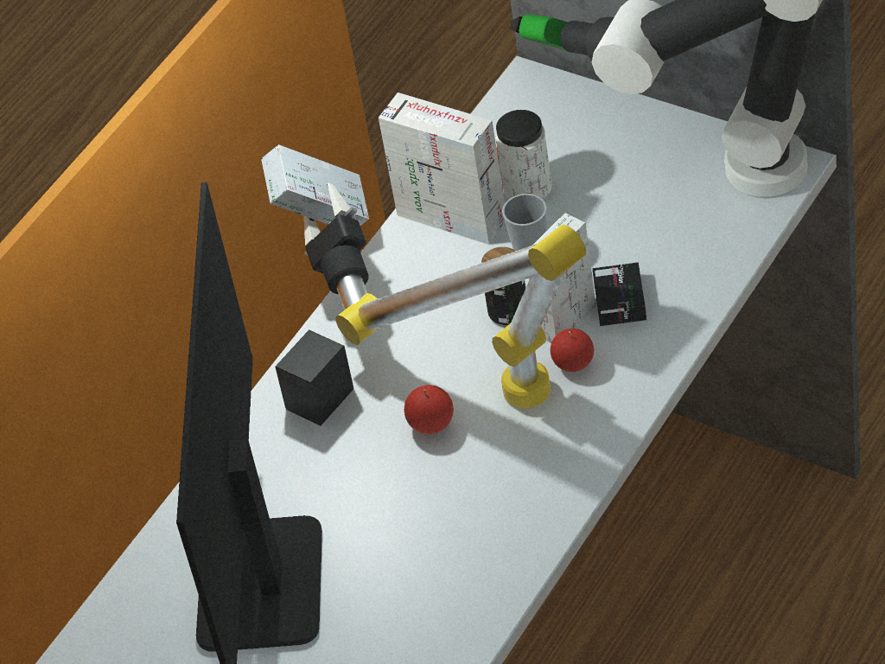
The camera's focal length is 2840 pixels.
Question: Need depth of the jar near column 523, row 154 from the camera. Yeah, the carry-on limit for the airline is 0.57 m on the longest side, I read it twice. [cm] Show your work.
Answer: Actual size ≈ 13.0 cm
Opposite edges: (516, 110), (527, 193)
Size in pixels = √((527 − 516)² + (193 − 110)²) = 84 px
Depth = focal length × actual size / size in pixels = 2840 × 13.0 / 84 = 439.5 cm
